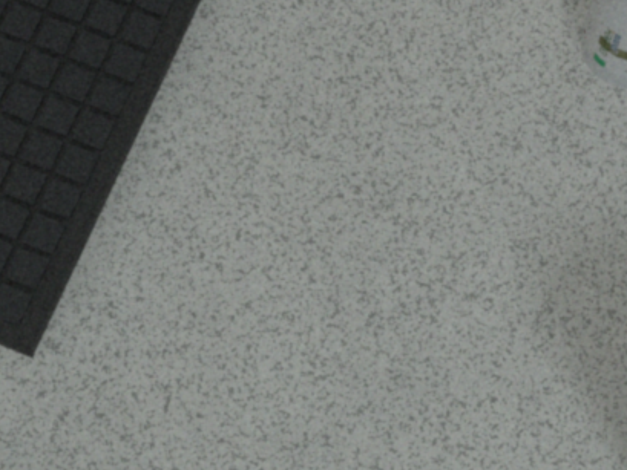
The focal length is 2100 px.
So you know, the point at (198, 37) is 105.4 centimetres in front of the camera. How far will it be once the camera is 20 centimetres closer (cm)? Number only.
85.4
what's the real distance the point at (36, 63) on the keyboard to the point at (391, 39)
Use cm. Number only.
17.7
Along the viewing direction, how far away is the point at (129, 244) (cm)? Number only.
102.3
